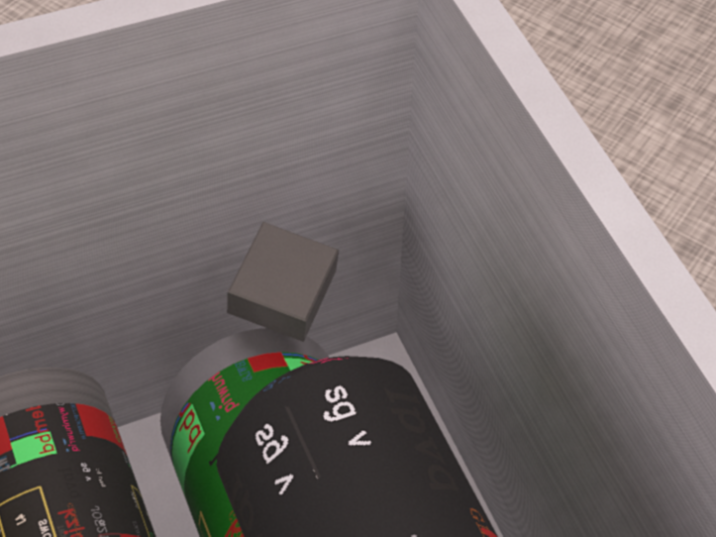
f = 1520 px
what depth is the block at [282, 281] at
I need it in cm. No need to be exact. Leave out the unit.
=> 53
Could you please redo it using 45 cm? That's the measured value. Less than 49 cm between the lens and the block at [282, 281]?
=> Yes
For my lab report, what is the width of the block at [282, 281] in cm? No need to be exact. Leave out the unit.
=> 3
